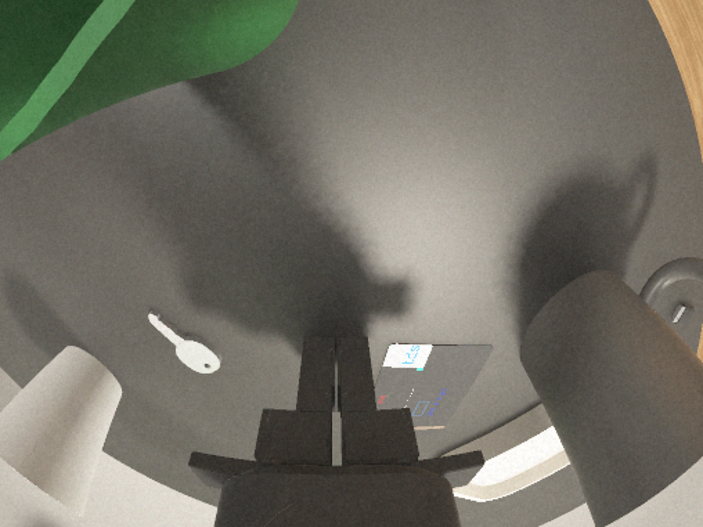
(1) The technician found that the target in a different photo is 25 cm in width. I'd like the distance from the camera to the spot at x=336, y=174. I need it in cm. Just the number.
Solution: 9.5
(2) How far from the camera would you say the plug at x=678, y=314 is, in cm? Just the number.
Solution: 13.8
